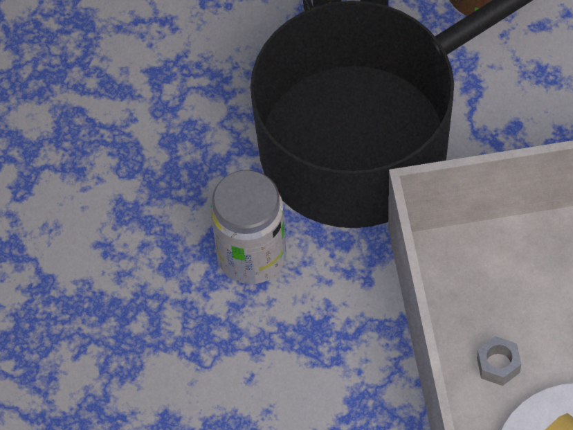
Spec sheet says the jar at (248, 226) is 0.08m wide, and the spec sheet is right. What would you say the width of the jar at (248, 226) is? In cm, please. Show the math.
Real size = 8.0 cm (as stated)
There's nothing to calculate: the width is 8.0 cm.
